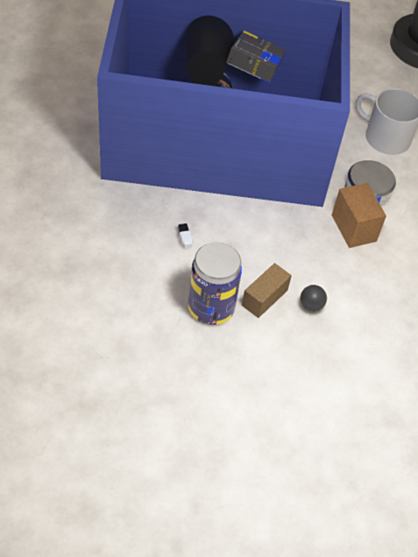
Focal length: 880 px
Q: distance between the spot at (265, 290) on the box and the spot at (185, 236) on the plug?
approx. 0.17 m
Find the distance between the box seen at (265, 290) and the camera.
approx. 1.34 m
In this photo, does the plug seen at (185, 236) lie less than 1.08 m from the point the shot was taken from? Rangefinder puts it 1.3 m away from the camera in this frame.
no
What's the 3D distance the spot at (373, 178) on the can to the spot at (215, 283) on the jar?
approx. 0.38 m
